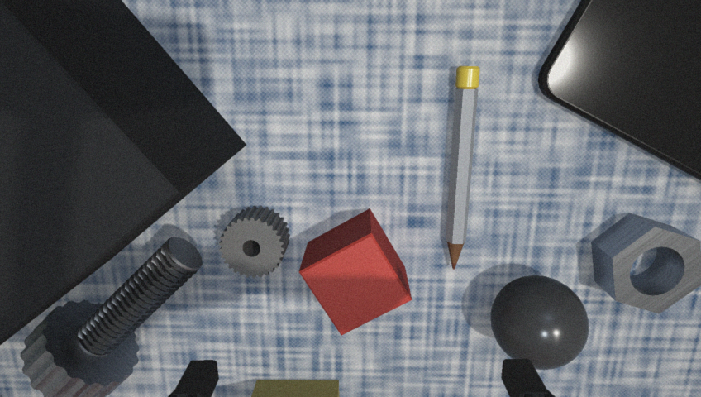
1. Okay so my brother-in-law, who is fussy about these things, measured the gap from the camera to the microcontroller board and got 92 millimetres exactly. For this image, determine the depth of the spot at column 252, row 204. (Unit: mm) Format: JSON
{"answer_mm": 226}
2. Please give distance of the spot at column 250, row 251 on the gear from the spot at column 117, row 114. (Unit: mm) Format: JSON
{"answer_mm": 99}
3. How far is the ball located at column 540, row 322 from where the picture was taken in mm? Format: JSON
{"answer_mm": 197}
